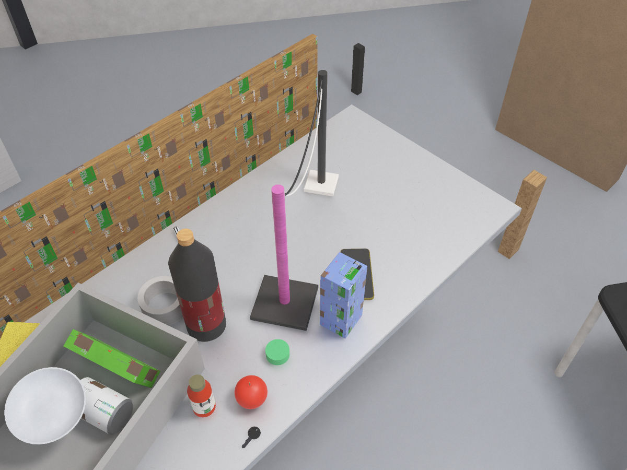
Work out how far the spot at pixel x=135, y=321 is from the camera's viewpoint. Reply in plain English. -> Approximately 1.32 metres.
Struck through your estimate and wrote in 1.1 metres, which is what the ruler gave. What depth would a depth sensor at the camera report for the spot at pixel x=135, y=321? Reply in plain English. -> The camera is 1.1 metres from the spot at pixel x=135, y=321.
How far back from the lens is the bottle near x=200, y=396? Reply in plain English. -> That's 1.02 metres.
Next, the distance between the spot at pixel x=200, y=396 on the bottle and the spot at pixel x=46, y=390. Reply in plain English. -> 0.25 metres
